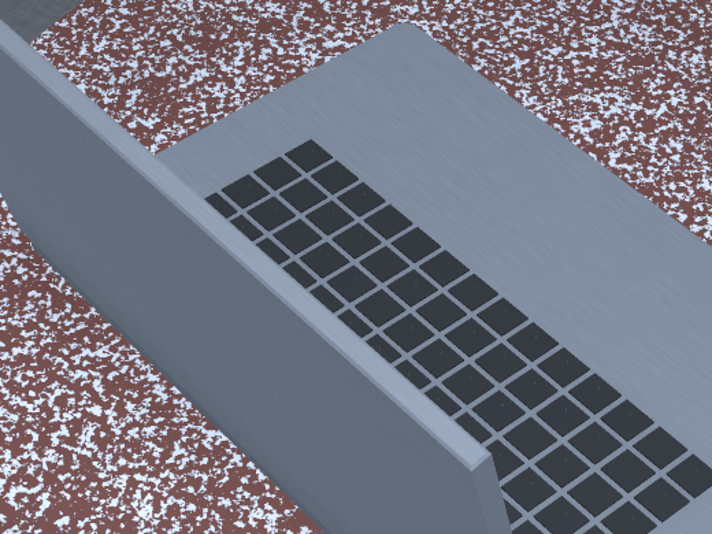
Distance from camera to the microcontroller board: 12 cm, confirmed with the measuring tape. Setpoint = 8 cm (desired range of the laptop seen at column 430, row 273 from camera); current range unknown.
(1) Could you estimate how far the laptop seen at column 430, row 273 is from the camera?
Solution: around 93 cm
